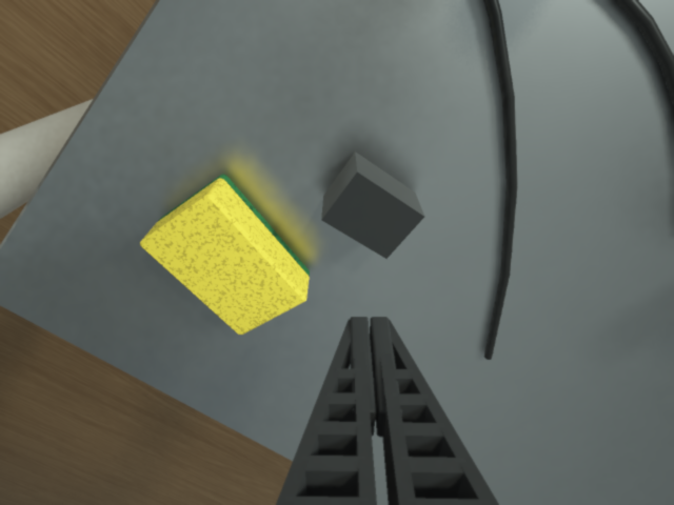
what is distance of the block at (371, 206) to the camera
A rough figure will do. I'd say 9in.
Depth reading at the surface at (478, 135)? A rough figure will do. I'd estimate 9in.
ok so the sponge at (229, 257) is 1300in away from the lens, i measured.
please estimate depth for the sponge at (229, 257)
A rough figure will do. Roughly 9in. The 1300in figure must have the wrong number or unit.
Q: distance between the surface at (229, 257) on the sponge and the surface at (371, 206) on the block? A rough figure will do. ~4in
